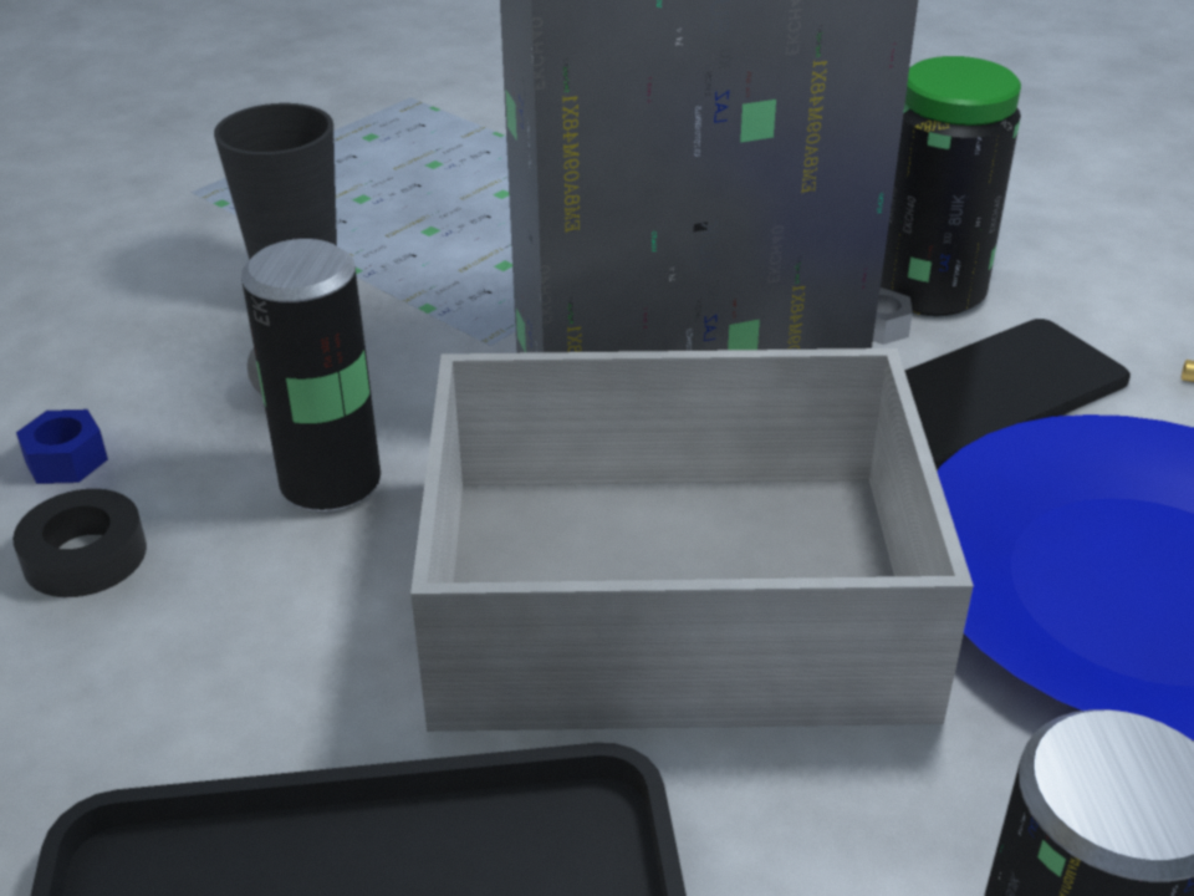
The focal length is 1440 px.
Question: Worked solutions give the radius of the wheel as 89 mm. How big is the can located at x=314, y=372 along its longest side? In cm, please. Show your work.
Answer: Depth ≈ 70.8 cm
Opposite edges: (293, 241), (338, 511)
Size in the image = √((338 - 293)² + (511 - 241)²) = 274 px
Real size = depth · size in the image / focal length = 70.8 · 274 / 1440 = 13.5 cm
